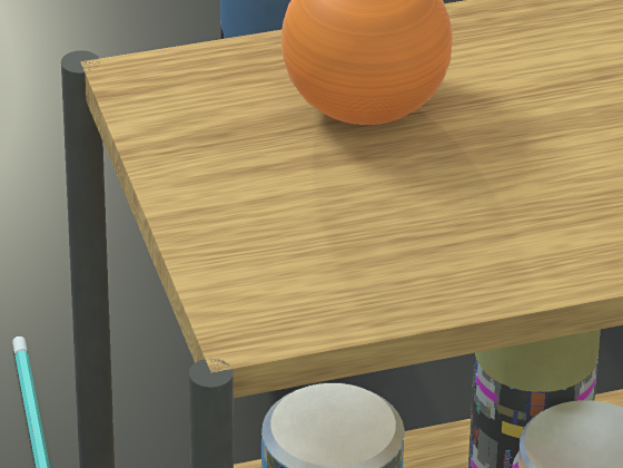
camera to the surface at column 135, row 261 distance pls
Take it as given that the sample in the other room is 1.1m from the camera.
1.79m

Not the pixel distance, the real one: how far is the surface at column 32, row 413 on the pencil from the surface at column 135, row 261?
0.15m

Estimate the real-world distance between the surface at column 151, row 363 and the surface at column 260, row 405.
0.07m

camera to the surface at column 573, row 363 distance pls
1.52m

